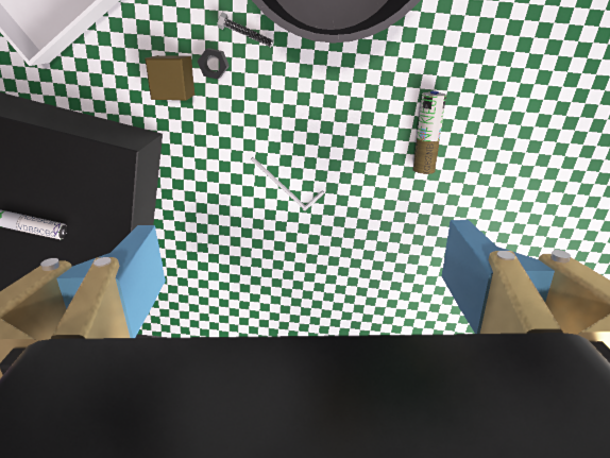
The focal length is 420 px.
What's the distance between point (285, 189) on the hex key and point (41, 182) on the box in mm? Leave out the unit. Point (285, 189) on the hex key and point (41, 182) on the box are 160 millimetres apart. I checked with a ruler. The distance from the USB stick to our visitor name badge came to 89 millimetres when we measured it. 160
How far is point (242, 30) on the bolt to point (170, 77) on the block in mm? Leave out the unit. 53
